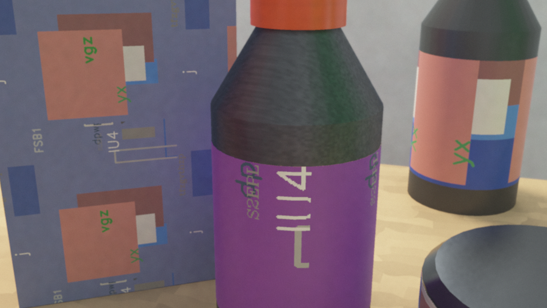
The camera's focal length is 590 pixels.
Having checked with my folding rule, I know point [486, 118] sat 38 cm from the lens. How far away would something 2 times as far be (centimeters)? 76 cm
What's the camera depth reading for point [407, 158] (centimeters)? approx. 95.5 cm
